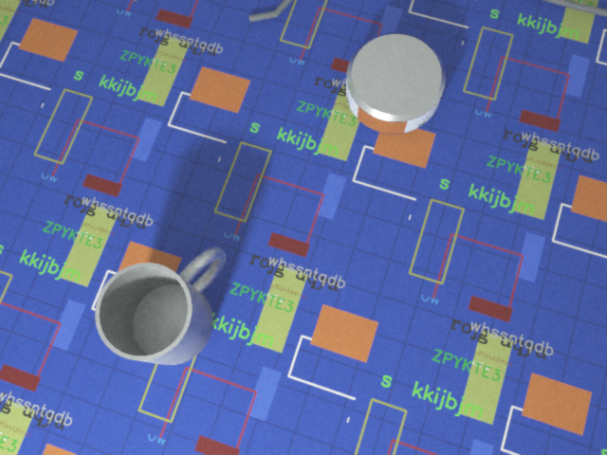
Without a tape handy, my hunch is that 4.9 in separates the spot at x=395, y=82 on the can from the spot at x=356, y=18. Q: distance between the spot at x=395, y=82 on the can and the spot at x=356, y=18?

3.8 in.

